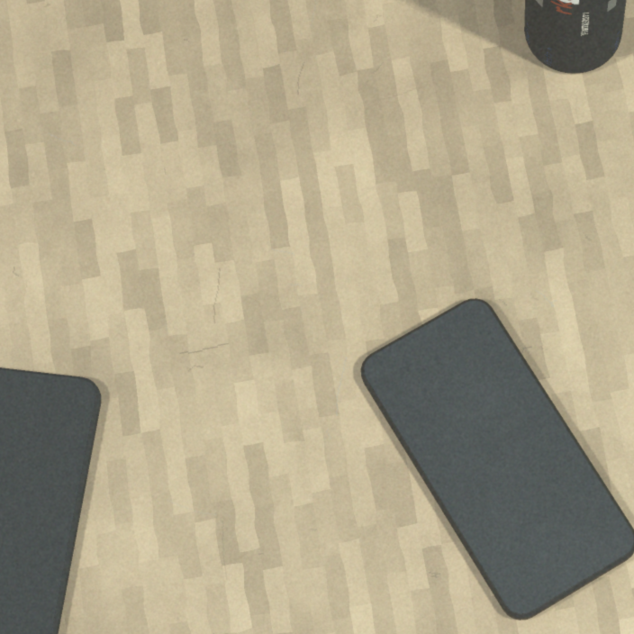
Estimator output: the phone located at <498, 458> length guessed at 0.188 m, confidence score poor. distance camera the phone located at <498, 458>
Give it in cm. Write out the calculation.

True size ~ 15.9 cm
Edges: (418, 326), (580, 588)
Size in the image = sqrt((580 - 418)**2 + (588 - 326)**2) = 308 px
Focal length ~ 2200 px
Distance from the camera = focal length * true size / size in the image = 2200 * 15.9 / 308 = 113.6 cm
